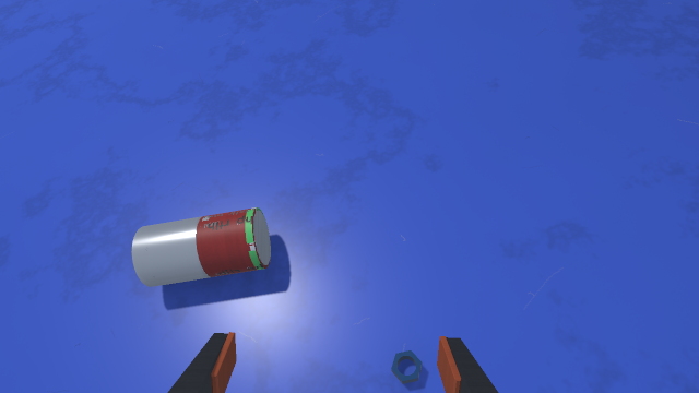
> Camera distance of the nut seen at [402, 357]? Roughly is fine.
16 cm.
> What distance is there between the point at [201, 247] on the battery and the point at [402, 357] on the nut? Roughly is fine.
9 cm.
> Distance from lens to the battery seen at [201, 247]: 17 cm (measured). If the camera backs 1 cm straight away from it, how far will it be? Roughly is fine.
18 cm.
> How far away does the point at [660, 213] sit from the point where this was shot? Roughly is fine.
18 cm.
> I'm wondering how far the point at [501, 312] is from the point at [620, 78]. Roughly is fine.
14 cm.
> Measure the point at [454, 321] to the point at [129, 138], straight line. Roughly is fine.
20 cm.
